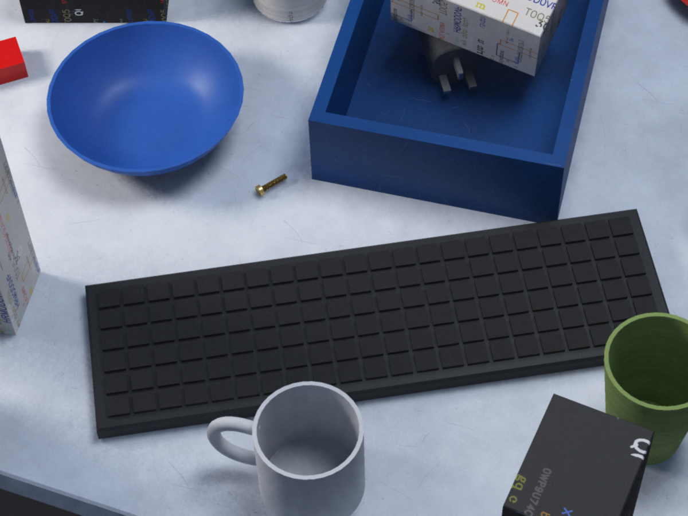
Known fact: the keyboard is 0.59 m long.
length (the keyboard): 0.59 m.
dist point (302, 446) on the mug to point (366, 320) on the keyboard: 0.15 m.
